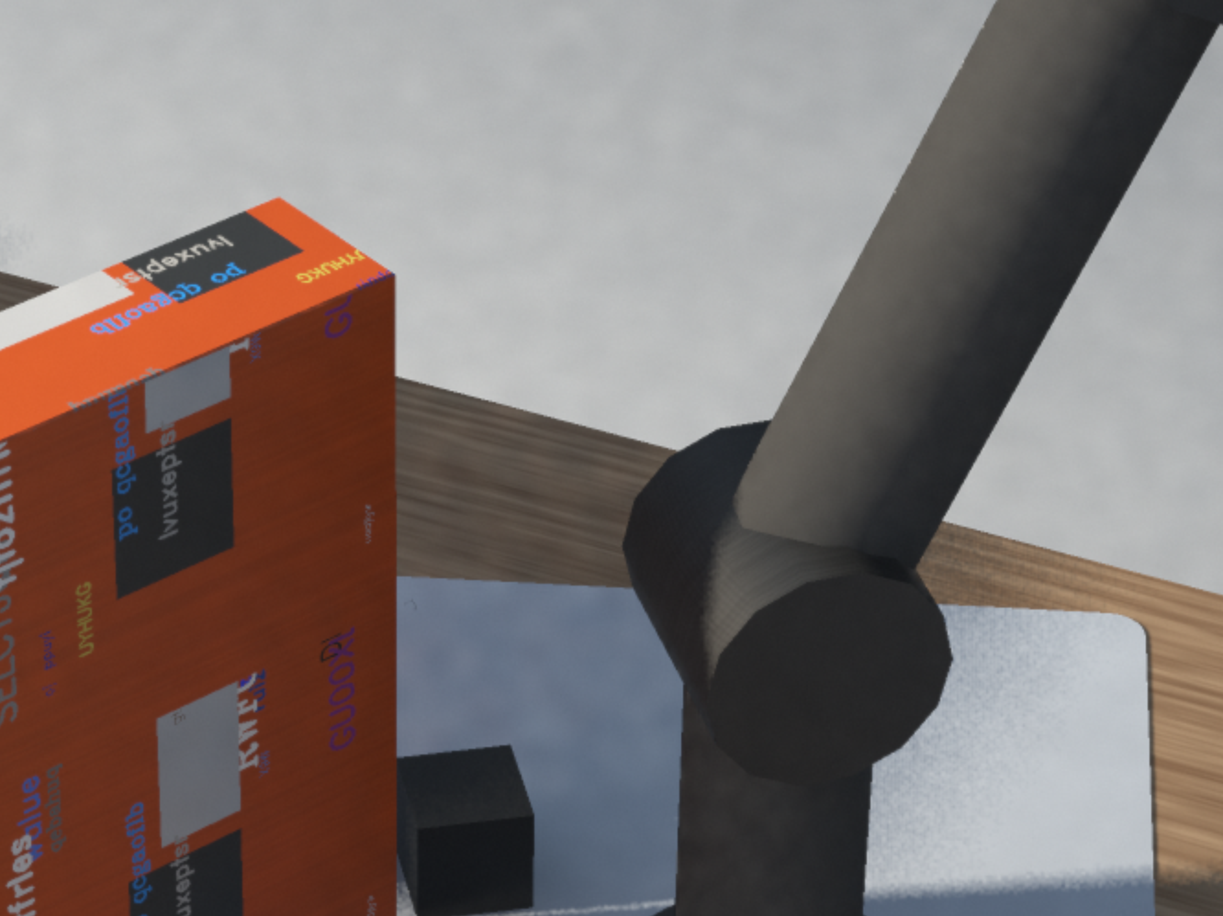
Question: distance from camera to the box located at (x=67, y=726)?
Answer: 1.55 m

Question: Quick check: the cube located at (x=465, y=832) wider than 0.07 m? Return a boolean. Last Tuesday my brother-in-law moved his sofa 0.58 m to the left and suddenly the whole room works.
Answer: False

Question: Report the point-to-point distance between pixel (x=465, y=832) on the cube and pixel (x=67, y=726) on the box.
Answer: 0.22 m

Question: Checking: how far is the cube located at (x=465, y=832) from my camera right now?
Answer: 1.74 m

